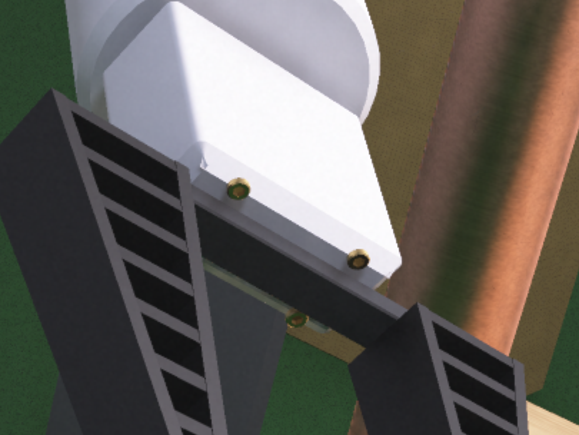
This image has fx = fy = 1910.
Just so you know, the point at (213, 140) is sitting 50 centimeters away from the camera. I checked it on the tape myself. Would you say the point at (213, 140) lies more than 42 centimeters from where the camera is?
yes
